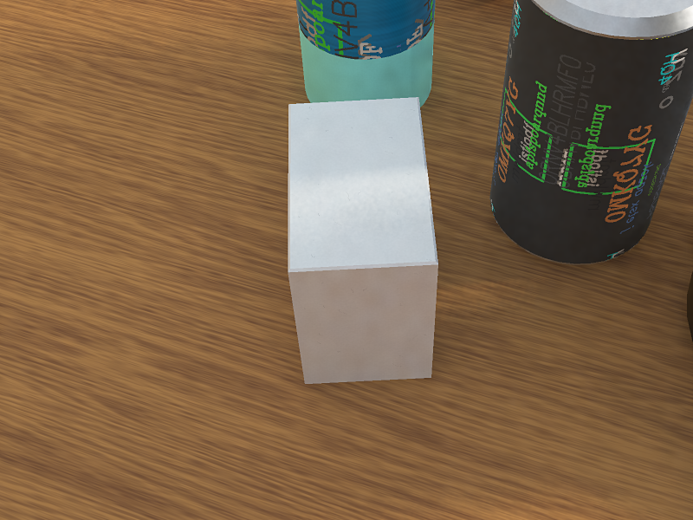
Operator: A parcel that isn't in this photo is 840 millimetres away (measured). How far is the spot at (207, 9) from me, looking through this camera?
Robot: 486 millimetres
